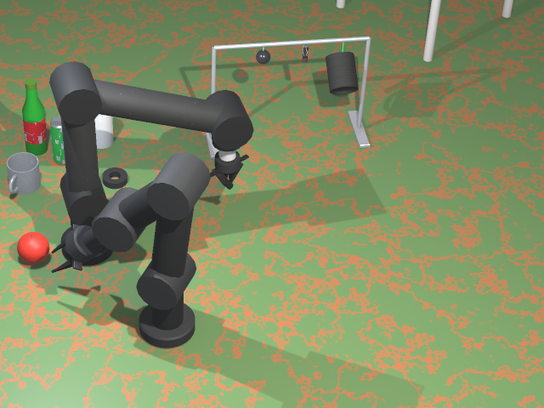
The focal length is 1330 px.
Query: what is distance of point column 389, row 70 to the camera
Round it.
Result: 4.1 m
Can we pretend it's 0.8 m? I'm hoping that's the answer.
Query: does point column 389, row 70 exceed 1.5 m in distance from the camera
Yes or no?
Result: yes
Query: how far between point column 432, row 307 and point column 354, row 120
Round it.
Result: 0.7 m
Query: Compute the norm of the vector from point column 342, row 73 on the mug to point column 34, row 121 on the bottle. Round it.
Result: 0.8 m
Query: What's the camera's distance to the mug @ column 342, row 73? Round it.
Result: 3.6 m
